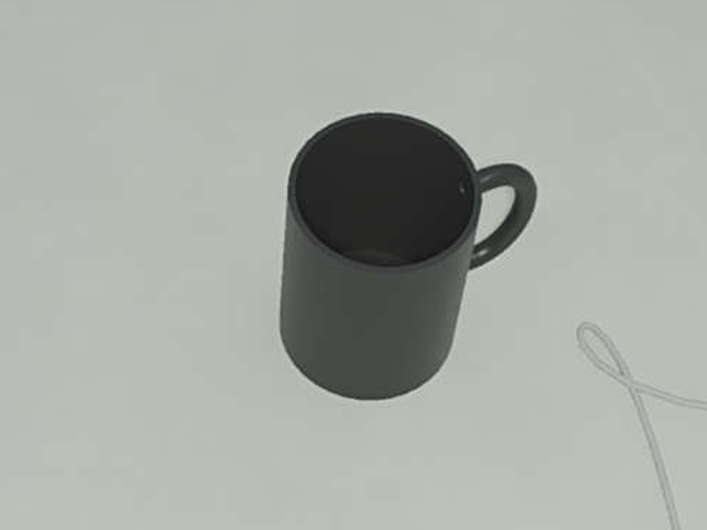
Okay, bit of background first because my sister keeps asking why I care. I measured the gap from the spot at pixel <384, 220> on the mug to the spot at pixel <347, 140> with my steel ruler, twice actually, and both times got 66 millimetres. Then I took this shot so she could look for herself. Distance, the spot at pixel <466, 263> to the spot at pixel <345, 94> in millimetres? 172
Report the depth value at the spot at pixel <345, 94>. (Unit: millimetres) 962
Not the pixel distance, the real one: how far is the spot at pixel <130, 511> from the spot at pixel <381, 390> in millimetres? 121
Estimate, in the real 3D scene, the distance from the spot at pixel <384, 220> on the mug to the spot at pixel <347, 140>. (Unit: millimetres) 66
